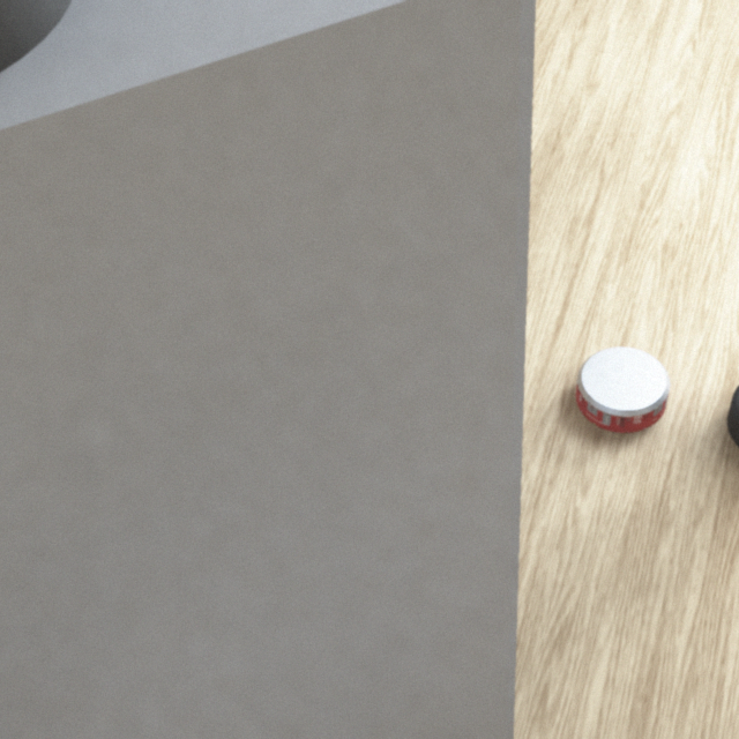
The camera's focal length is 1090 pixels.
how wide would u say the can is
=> 8.4 centimetres.
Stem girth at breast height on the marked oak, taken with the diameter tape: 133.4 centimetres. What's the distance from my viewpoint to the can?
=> 102.8 centimetres.
